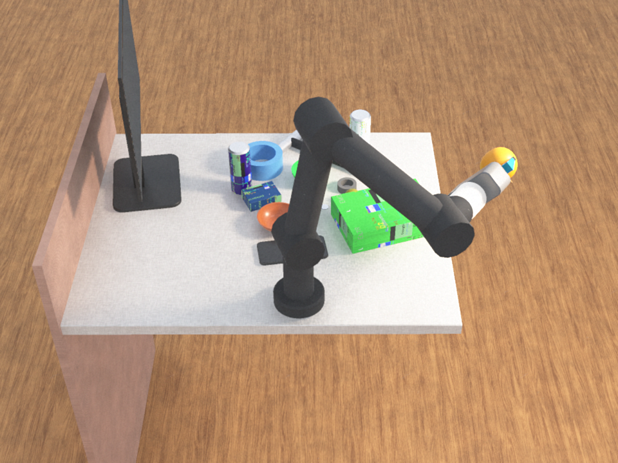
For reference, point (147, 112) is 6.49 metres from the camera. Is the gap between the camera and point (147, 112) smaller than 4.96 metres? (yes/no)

no

